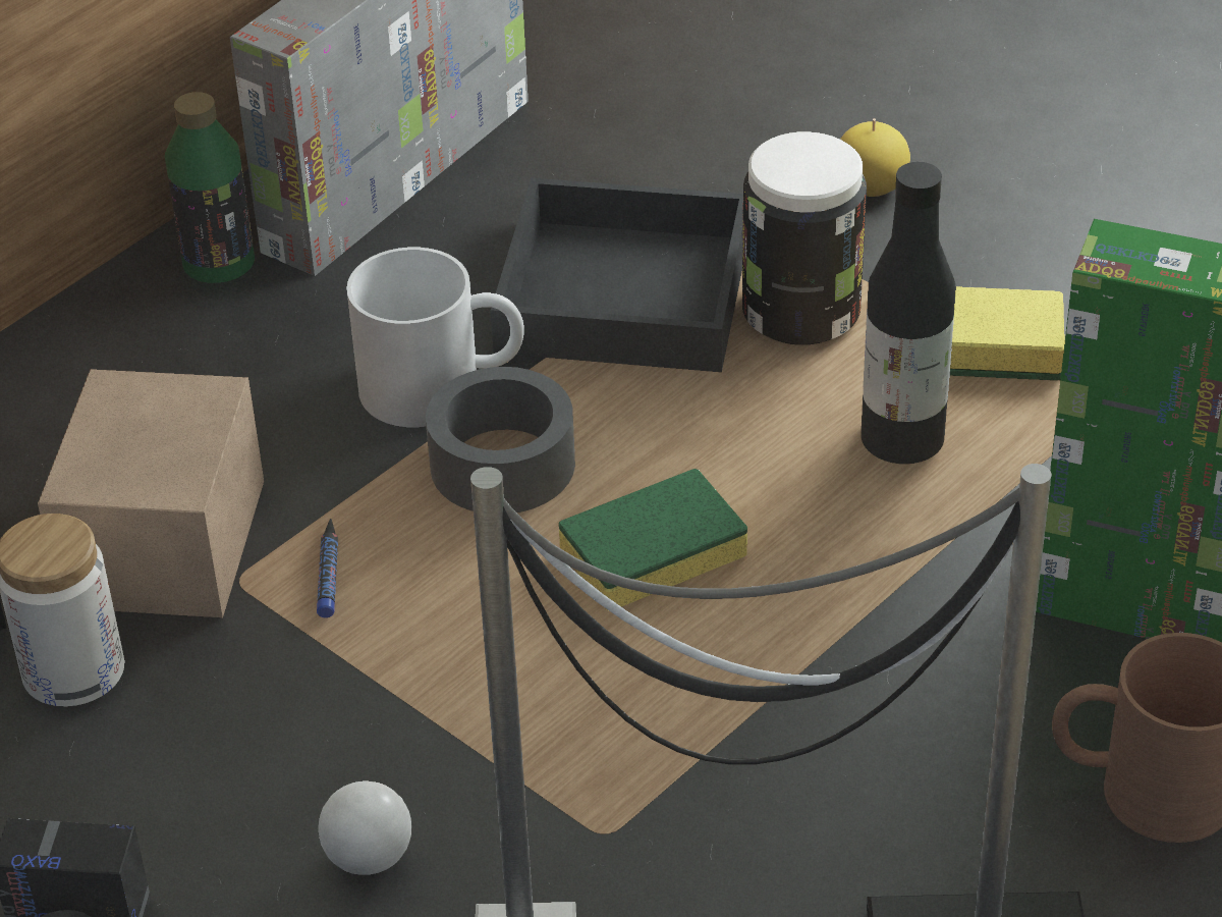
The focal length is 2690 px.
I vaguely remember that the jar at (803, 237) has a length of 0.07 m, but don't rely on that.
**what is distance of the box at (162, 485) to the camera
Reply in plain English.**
Close to 1.77 m.

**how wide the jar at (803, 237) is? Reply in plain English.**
0.09 m, roughly.

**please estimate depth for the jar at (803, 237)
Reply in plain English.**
Around 1.94 m.

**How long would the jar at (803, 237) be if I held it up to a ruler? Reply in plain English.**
About 0.16 m, I think.

